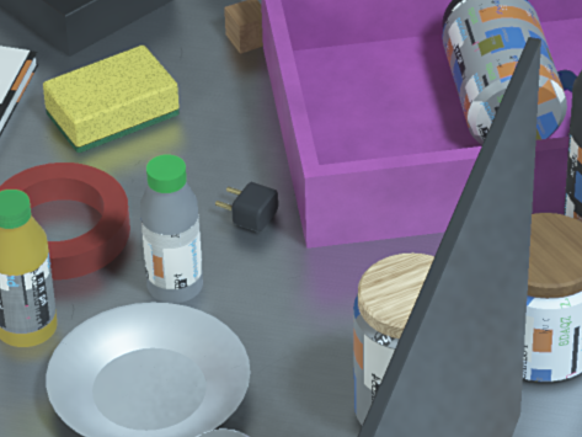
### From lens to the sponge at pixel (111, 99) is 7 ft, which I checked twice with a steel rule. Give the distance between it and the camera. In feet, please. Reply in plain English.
According to the information above, 7 ft.

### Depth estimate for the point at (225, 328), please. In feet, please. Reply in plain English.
The camera is 6.4 ft from the point at (225, 328).

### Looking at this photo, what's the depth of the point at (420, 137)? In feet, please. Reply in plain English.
7 ft.

